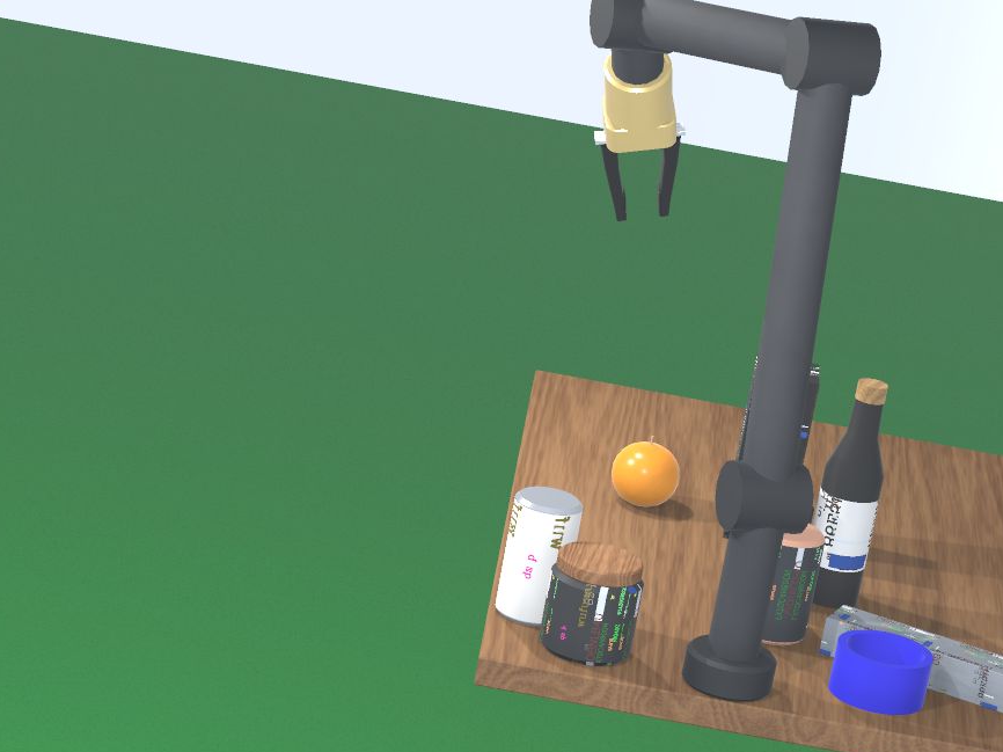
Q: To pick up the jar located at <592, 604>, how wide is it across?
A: 9 cm
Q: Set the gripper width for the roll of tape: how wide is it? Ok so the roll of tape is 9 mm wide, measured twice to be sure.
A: 9 mm can't be right. It looks like about 9 cm.
